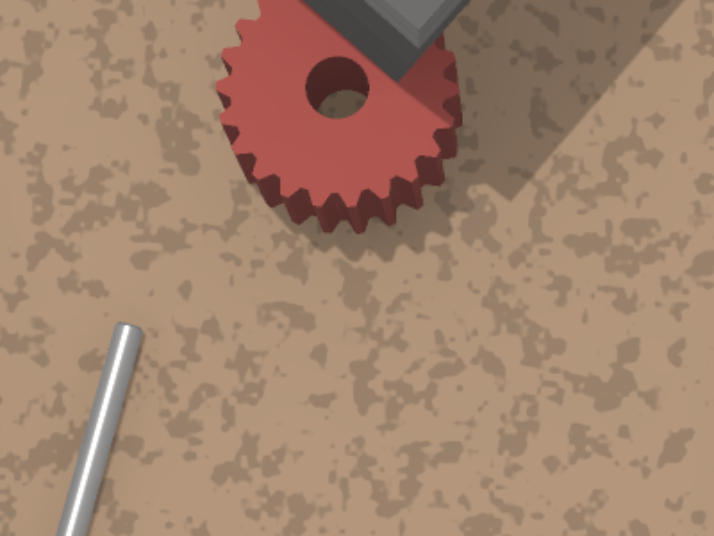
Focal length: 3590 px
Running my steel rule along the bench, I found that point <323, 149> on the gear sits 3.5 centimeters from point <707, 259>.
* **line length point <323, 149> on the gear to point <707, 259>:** 3.5 centimeters
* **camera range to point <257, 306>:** 30 centimeters
